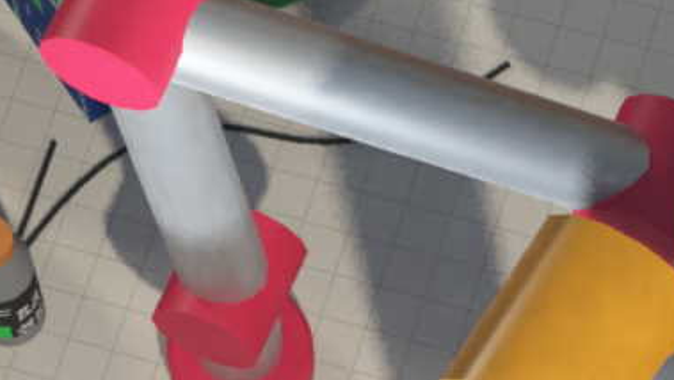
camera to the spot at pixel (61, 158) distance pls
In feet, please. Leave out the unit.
8.6
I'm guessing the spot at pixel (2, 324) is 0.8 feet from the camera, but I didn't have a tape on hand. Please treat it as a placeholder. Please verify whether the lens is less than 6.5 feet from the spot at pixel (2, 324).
no
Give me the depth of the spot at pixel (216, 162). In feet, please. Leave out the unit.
7.4
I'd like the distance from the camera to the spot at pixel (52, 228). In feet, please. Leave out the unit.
8.6
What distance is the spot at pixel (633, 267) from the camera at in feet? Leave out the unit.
6
